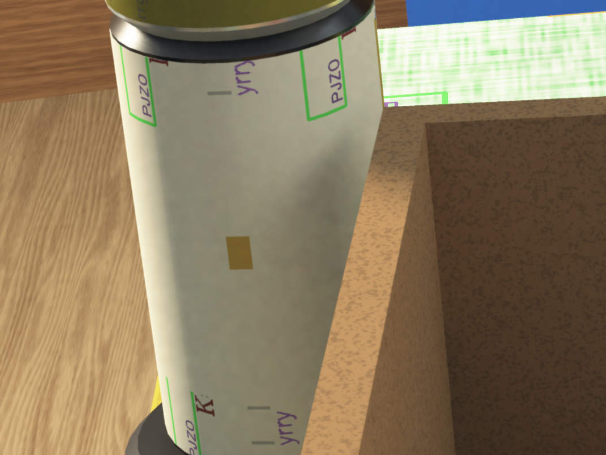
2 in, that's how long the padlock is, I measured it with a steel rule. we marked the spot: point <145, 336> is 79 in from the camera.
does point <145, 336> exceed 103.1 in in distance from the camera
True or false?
False.
